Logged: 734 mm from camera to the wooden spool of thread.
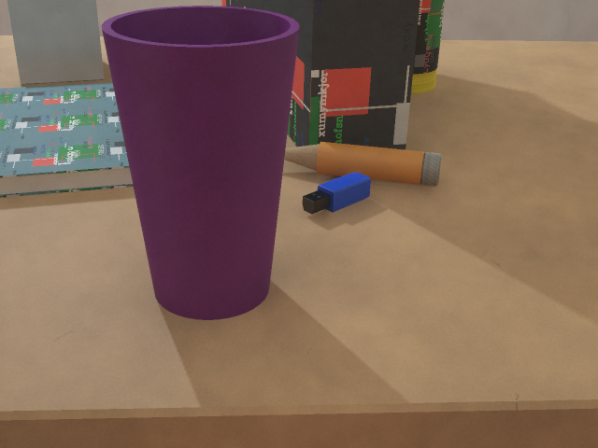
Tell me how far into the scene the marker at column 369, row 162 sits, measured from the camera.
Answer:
379 mm
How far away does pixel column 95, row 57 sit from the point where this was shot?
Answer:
539 mm
